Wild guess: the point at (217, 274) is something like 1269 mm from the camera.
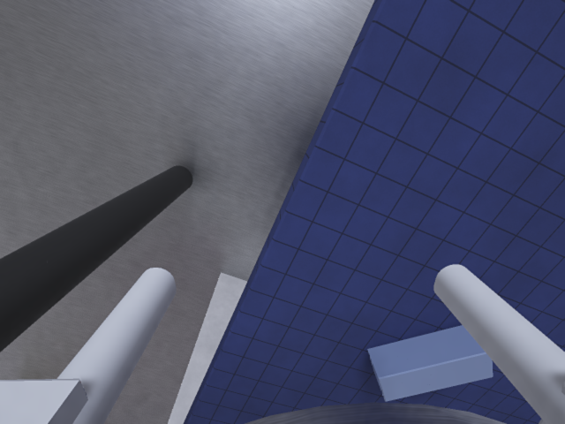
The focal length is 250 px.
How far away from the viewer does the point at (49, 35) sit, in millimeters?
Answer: The point at (49, 35) sits about 735 mm away.
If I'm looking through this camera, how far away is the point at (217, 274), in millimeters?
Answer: It's about 1048 mm away.
